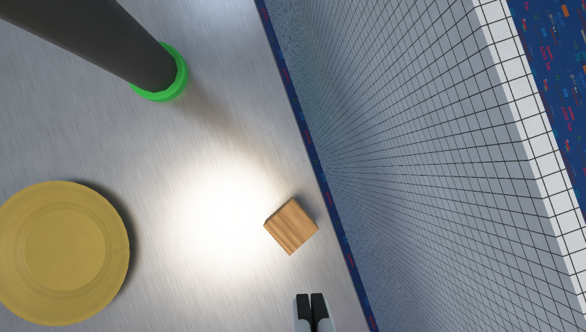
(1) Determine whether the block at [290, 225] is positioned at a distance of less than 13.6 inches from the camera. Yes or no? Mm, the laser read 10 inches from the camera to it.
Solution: yes
